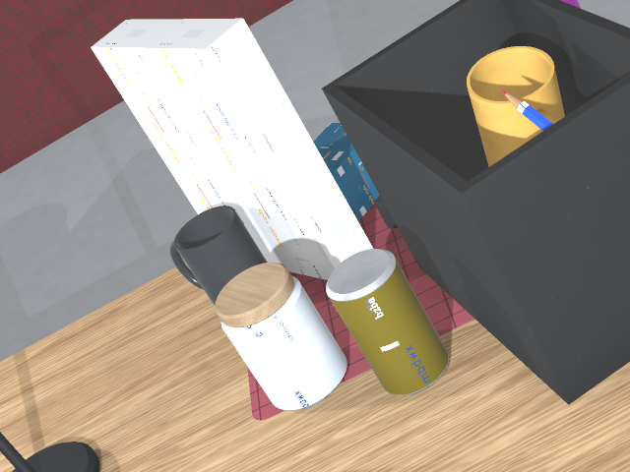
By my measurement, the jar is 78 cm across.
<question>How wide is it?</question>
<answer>It looks closer to 78 millimeters, so I'd double-check that 78 cm.</answer>
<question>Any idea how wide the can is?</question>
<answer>Approx. 64 millimeters</answer>
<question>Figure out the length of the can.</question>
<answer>Approx. 134 millimeters</answer>
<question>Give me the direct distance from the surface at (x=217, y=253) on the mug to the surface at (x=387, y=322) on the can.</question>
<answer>Approx. 285 millimeters</answer>
